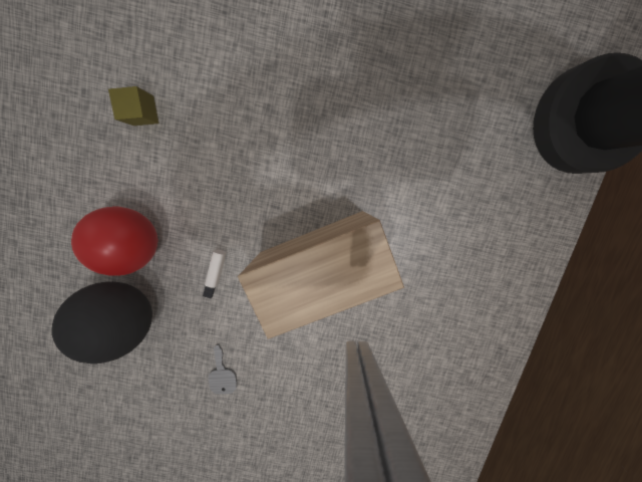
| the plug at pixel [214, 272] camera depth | 9.7 inches. |
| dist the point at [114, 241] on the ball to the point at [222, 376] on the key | 6.5 inches. |
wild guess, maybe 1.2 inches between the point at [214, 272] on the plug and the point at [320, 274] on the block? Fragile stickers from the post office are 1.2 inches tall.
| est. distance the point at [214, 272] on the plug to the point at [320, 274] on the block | 4.5 inches. |
